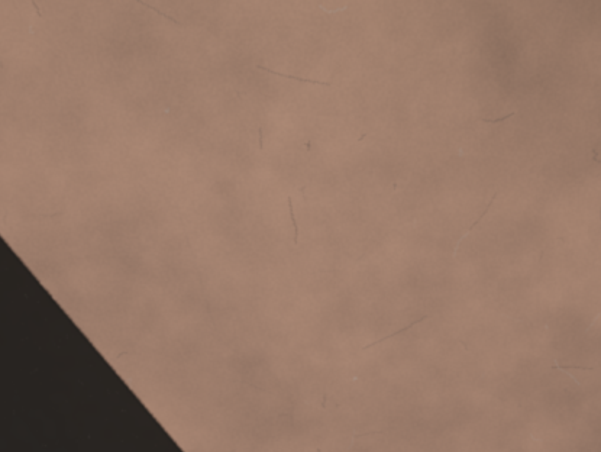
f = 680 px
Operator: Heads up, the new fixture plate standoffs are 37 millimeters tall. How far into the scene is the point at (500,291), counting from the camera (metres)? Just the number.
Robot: 0.252
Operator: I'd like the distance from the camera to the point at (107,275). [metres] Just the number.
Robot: 0.257
